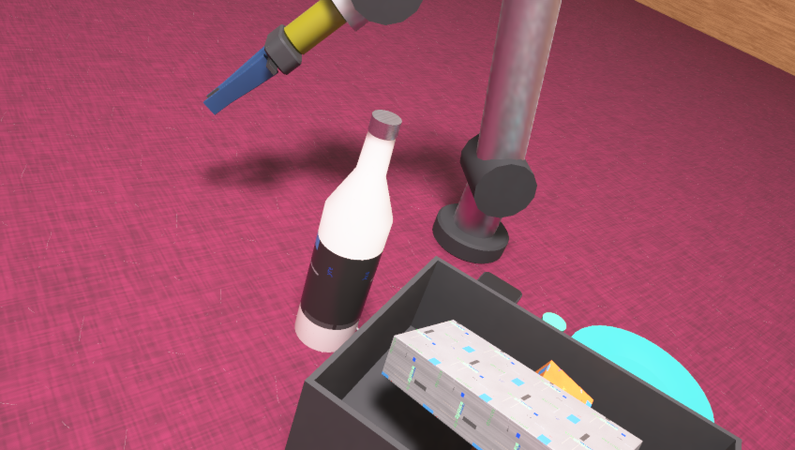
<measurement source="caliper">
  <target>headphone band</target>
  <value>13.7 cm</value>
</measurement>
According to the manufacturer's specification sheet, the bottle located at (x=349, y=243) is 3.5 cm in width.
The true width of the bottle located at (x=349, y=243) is 3.5 cm.
